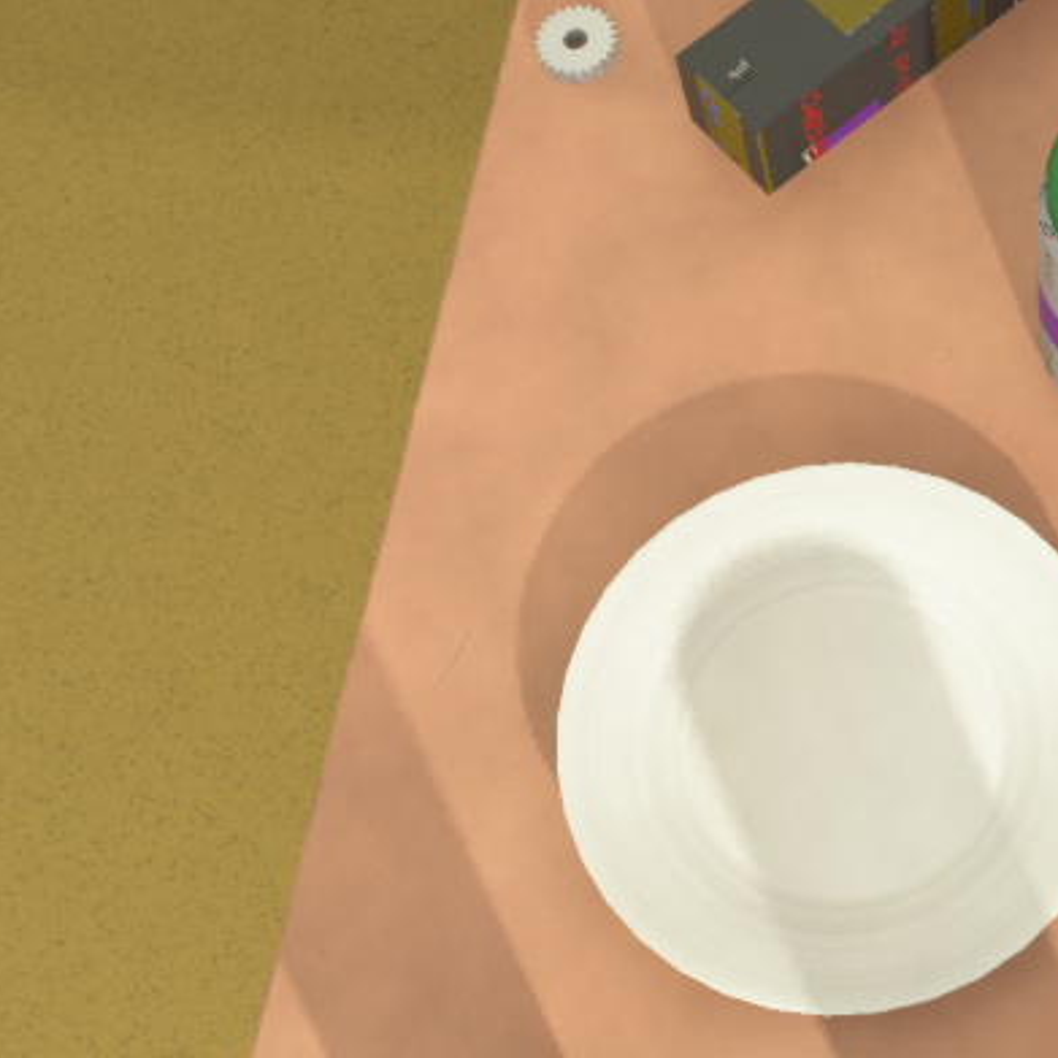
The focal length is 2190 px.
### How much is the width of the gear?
My estimate is 1.2 in.

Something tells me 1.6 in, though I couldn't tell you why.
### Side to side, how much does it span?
1.2 in

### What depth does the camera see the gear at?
About 31.7 in from the camera.

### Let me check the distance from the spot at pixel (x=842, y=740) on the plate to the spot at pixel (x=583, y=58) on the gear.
About 10.9 in.

